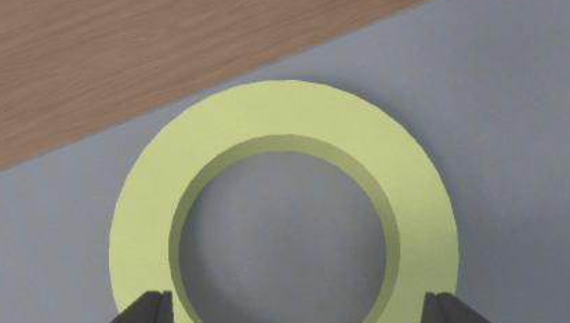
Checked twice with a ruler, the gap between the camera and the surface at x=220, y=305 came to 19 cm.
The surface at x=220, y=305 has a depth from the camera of 19 cm.
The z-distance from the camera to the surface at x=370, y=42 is 21 cm.
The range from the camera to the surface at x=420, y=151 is 18 cm.
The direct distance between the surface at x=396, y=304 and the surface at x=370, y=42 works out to 9 cm.
